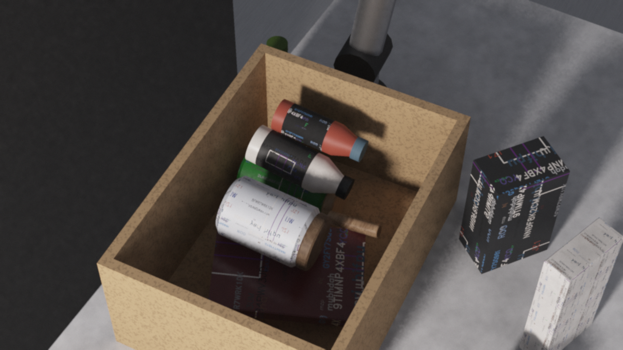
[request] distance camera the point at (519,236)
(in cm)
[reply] 143 cm
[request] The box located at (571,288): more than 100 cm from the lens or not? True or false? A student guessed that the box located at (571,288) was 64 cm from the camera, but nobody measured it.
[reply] true
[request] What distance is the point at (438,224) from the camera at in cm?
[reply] 147 cm
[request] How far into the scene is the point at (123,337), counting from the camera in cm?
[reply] 137 cm
